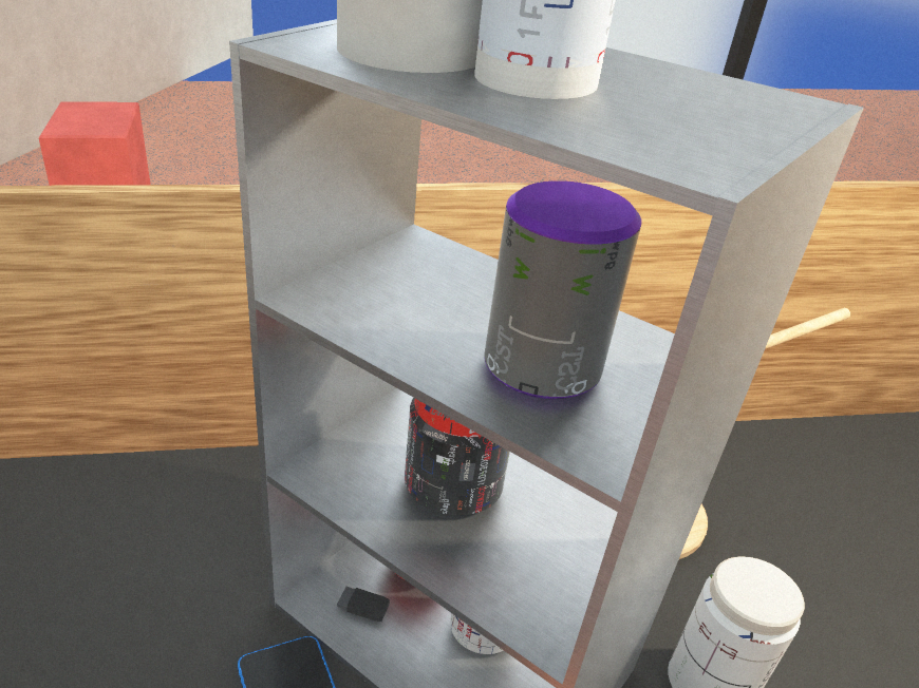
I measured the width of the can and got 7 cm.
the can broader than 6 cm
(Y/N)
Y

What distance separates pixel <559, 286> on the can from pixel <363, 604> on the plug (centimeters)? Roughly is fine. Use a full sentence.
The direct distance between pixel <559, 286> on the can and pixel <363, 604> on the plug works out to 42 cm.

